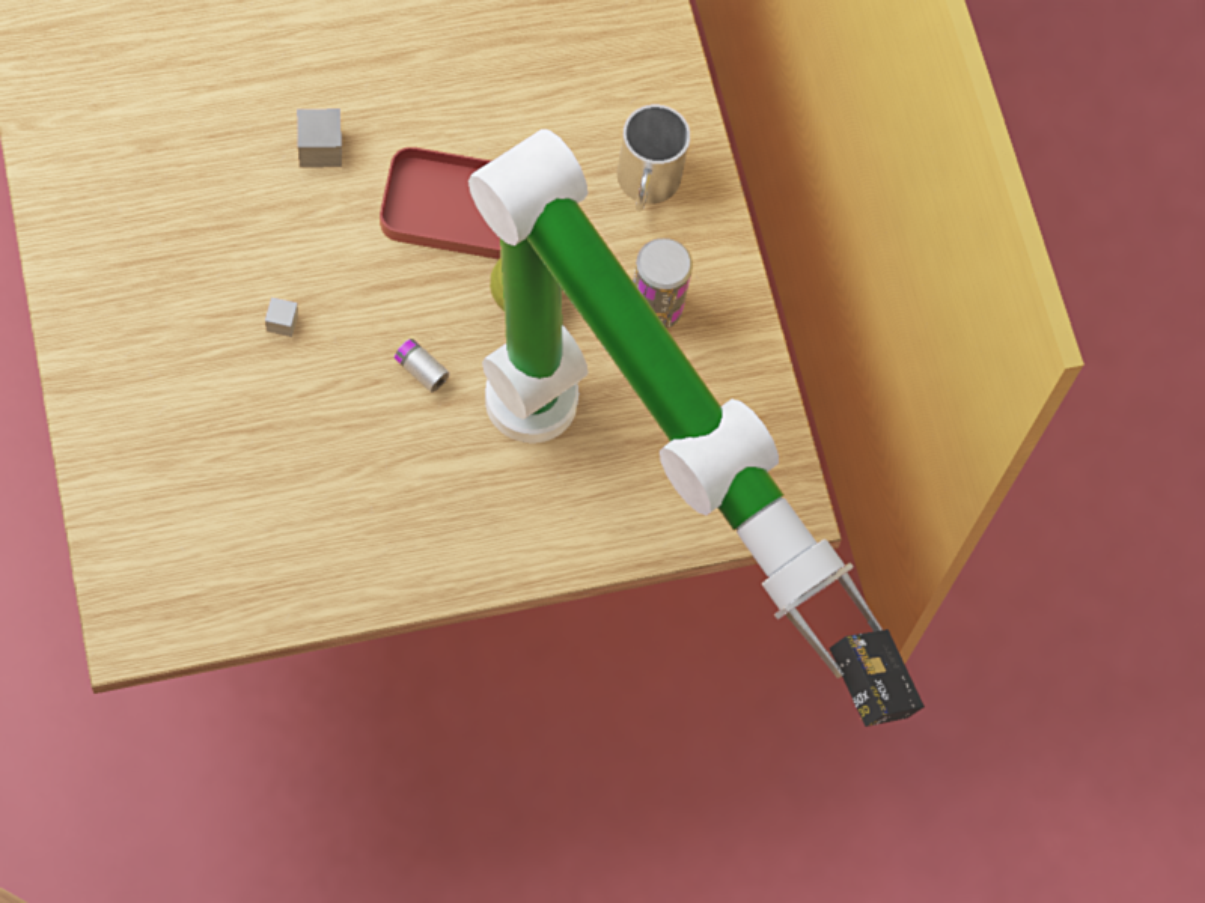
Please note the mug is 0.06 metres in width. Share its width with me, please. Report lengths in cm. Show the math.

True size = 6.0 cm (as stated)
No estimate is needed, so the answer is 6.0 cm.
